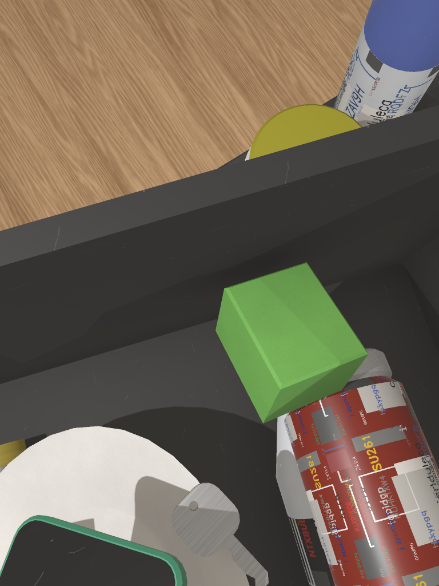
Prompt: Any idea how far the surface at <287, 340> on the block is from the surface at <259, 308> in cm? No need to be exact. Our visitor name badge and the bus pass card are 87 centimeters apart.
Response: Going straight from the surface at <287, 340> on the block to the surface at <259, 308> covers 2 centimeters.

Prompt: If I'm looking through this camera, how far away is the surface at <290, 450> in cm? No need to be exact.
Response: The depth of the surface at <290, 450> is 30 centimeters.

